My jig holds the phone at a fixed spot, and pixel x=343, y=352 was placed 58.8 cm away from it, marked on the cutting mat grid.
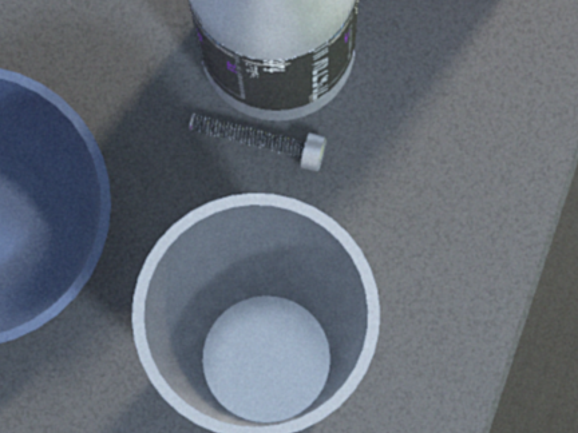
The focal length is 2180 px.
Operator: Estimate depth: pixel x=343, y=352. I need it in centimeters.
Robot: 58.8 centimetres.
